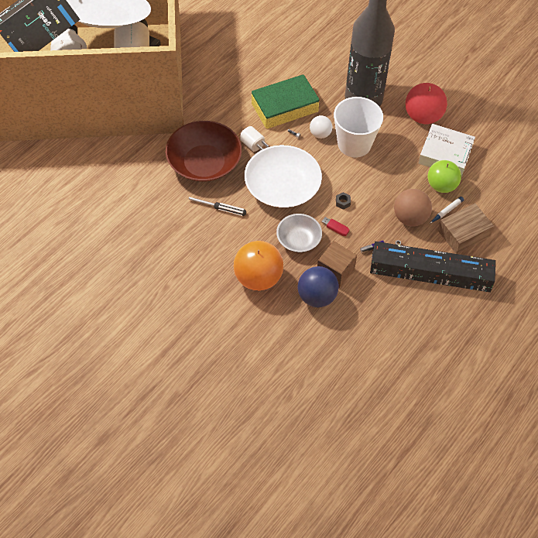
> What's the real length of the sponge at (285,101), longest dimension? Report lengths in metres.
Looks like 0.12 m.
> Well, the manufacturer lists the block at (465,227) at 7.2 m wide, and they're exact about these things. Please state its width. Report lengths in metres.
I think there's been a mix-up: it looks like 0.08 m, not 7.2 m.
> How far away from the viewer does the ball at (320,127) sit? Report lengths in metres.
The ball at (320,127) sits about 1.75 m away.
